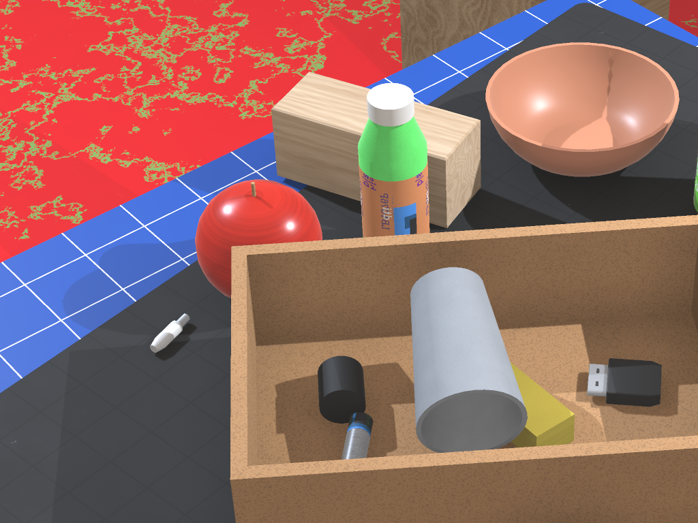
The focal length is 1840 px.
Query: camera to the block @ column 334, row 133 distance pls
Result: About 126.8 centimetres.
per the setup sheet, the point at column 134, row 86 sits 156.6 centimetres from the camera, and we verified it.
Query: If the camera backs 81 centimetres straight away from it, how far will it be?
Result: 237.6 centimetres.
